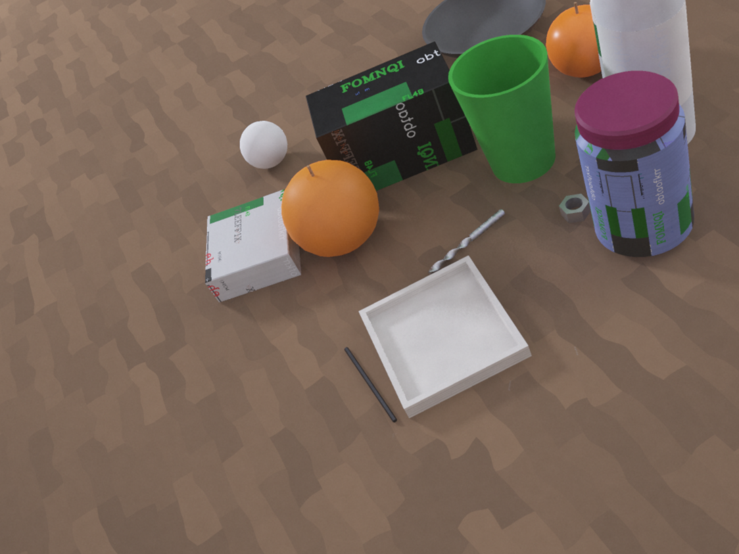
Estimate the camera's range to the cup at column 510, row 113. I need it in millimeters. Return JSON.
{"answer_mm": 610}
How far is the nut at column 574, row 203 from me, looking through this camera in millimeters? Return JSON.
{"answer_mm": 630}
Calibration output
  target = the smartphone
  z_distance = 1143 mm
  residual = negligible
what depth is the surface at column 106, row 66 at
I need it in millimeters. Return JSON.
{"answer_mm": 1074}
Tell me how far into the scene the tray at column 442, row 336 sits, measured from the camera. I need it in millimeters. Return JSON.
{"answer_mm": 590}
